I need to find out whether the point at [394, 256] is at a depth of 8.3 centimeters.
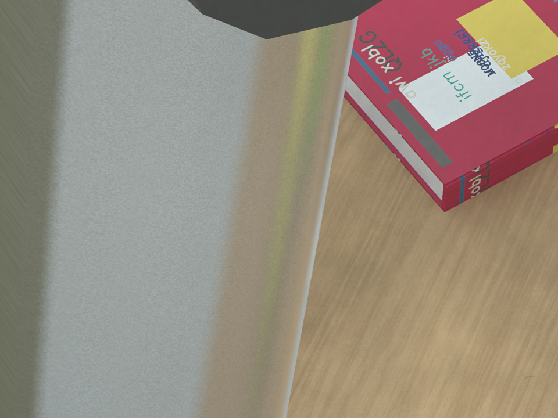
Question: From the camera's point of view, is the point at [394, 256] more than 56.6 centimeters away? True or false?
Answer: True.

